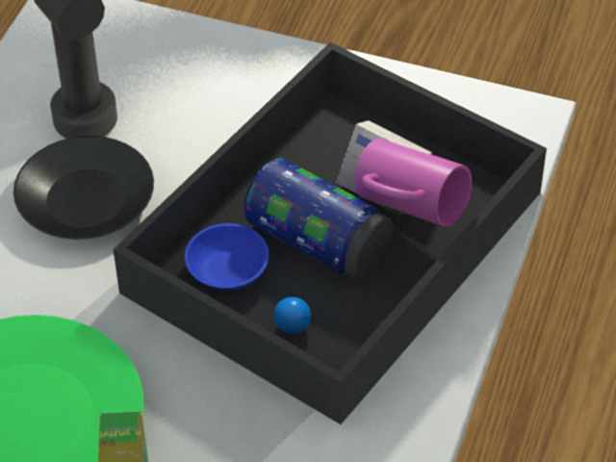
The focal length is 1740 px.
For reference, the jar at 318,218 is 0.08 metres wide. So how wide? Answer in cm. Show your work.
Actual size: about 8.0 cm, as given
There's nothing to calculate: the width is 8.0 cm.
